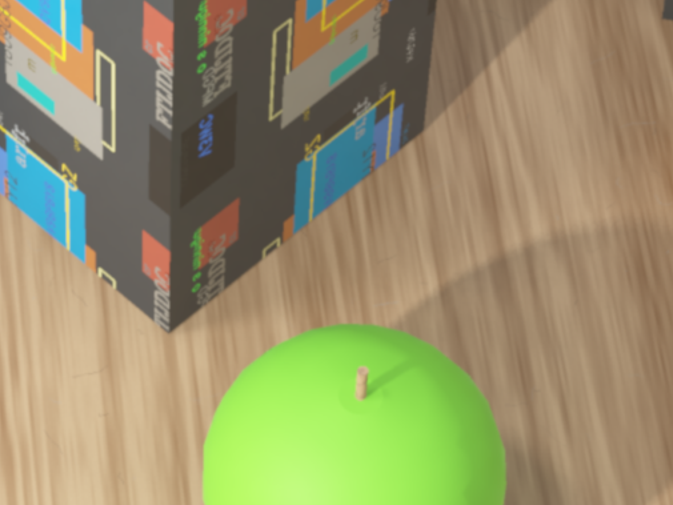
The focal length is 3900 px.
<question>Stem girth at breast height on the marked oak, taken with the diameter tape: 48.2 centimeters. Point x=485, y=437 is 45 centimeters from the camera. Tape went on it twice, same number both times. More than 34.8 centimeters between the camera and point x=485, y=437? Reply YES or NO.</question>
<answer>YES.</answer>
